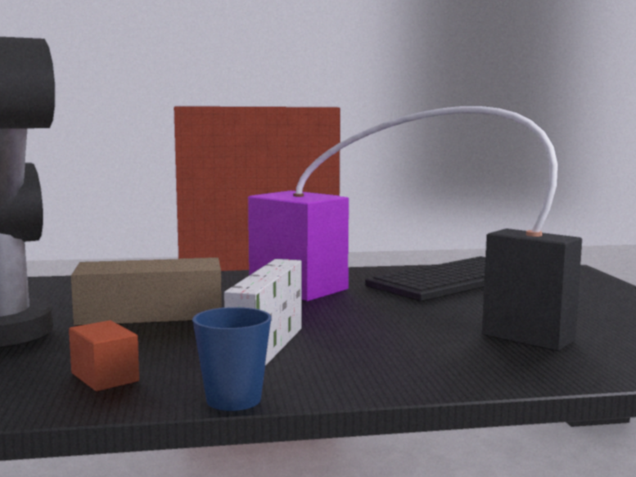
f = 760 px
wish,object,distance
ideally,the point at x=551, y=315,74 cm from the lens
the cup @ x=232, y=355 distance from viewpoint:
74.8 cm
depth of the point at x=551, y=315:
94.7 cm
